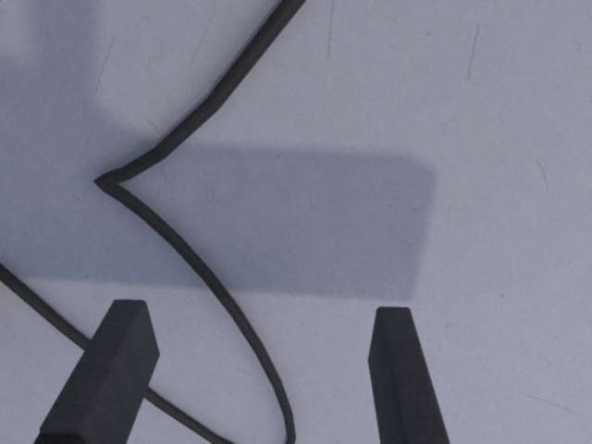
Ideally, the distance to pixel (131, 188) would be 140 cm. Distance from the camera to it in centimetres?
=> 12.1
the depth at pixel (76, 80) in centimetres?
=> 10.5
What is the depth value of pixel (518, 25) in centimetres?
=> 9.2
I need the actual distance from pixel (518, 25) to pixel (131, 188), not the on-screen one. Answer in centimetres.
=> 11.1
